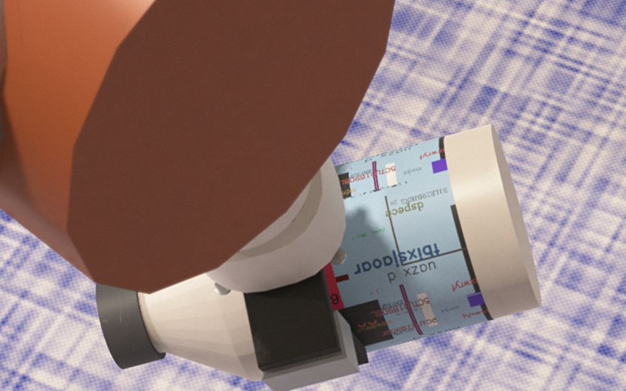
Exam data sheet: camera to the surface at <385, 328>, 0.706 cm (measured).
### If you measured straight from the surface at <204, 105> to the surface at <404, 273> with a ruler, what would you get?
0.232 m

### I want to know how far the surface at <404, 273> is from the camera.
0.695 m

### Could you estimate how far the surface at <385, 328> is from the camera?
That 0.706 cm doesn't fit this picture. I'd estimate 0.706 m.

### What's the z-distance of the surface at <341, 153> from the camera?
0.992 m

